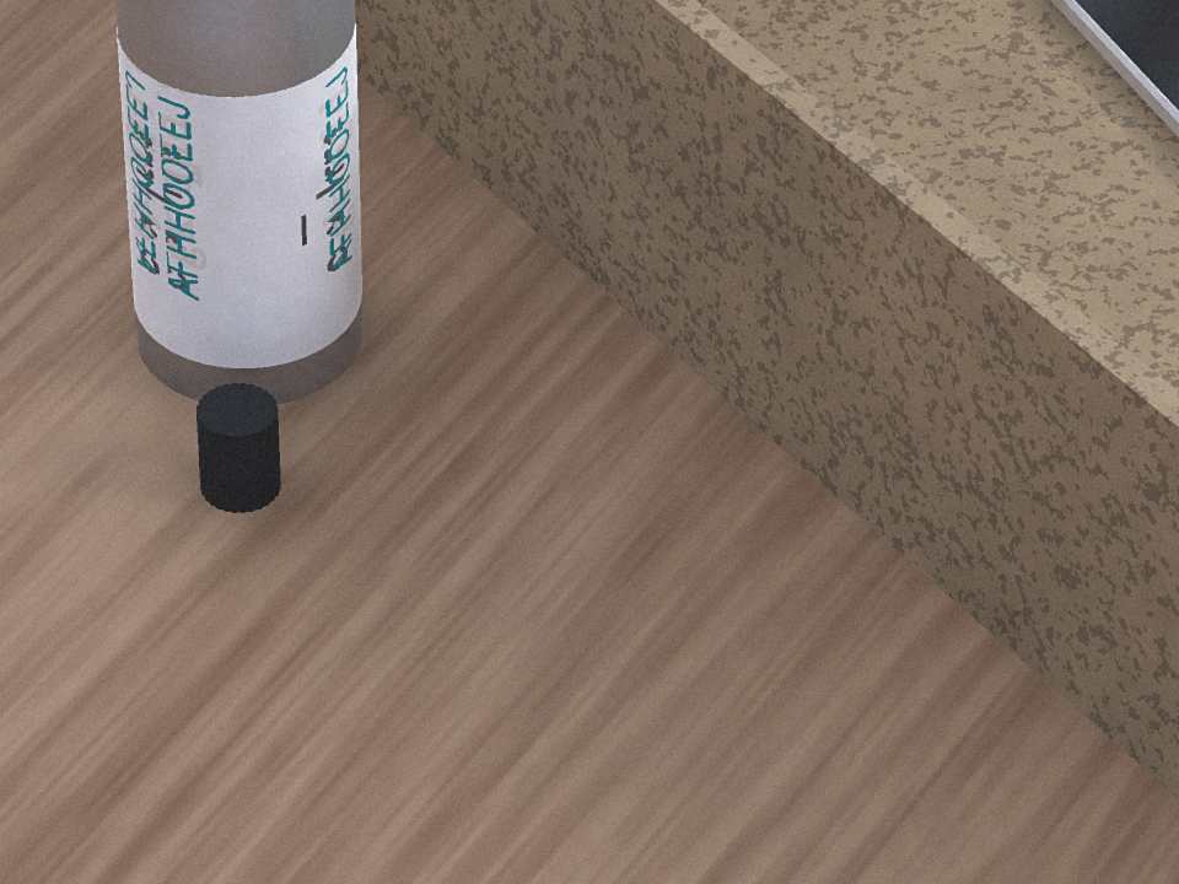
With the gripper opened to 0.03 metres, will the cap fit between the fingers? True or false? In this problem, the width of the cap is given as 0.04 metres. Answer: False
